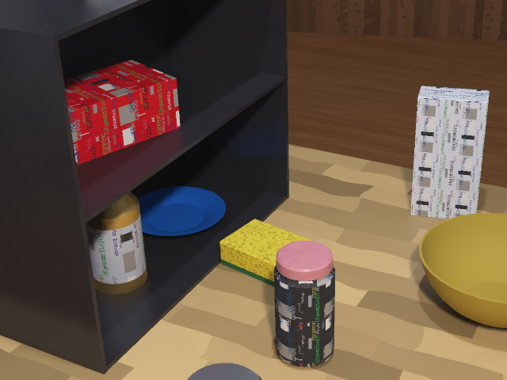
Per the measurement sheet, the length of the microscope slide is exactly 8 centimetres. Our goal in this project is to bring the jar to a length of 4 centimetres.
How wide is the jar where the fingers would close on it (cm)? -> ~6 centimetres
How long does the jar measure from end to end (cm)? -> ~14 centimetres
